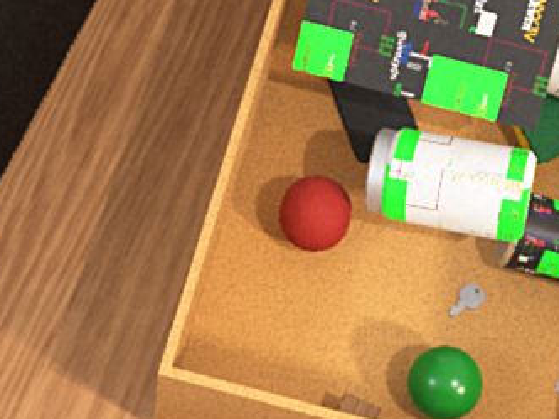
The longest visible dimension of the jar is 13.8cm.
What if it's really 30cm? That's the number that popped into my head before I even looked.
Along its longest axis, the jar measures 13.8cm.
